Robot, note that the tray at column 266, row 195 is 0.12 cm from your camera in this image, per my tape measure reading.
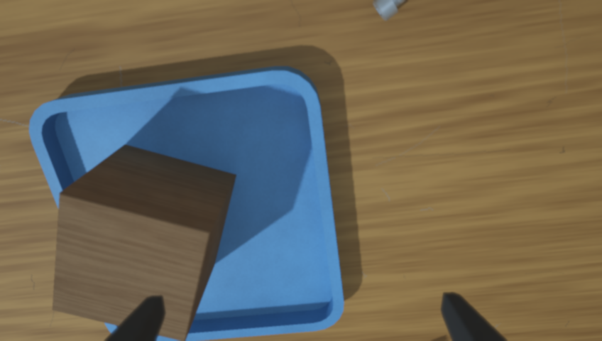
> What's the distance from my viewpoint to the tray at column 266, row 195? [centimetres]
0.12 cm can't be right. It looks like about 19.4 cm.
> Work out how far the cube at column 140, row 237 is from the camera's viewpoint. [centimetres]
14.4 cm
